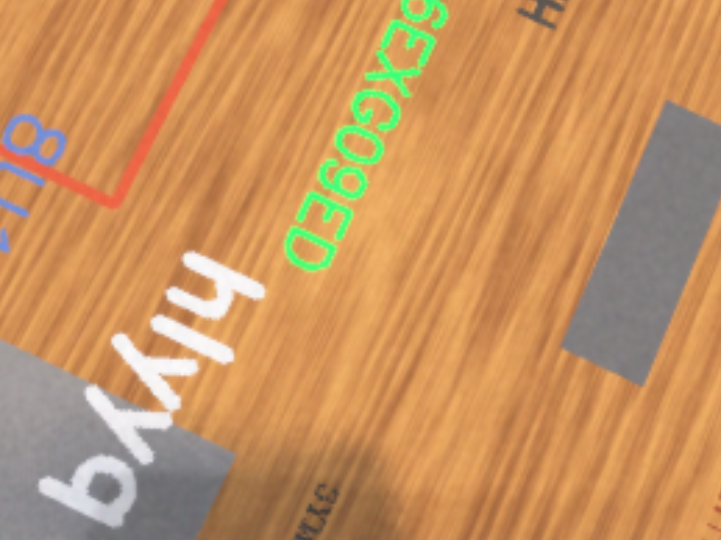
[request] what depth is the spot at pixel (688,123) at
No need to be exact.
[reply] 0.24 metres
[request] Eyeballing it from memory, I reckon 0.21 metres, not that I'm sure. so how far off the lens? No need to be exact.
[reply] 0.24 metres
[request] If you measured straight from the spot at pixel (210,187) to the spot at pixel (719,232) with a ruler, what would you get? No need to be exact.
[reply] 0.1 metres
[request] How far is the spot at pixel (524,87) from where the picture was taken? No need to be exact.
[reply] 0.24 metres
